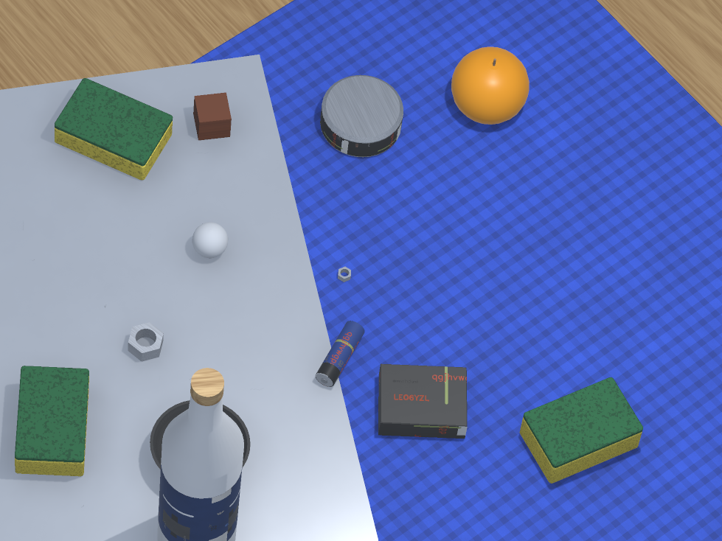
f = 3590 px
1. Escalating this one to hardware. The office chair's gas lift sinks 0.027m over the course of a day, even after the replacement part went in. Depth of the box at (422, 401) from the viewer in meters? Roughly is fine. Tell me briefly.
Maybe 3.6m.
